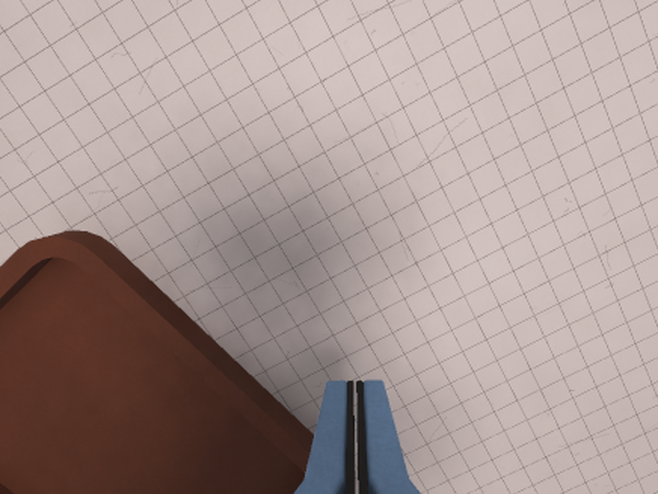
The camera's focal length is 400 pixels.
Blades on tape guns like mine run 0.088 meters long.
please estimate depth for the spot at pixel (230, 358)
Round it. 0.13 meters
